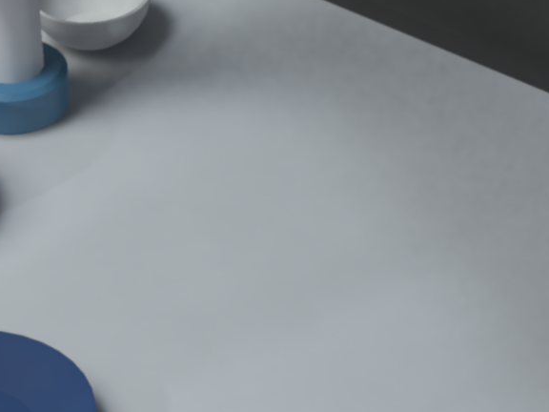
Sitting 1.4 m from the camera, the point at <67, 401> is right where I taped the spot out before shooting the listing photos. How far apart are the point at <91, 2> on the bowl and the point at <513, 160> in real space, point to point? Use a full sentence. A string stretched from the point at <91, 2> on the bowl to the point at <513, 160> would measure 0.32 m.
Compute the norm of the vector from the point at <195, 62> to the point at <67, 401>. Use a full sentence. The segment joining the point at <195, 62> and the point at <67, 401> has a length of 0.35 m.
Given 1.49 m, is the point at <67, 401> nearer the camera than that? Yes.
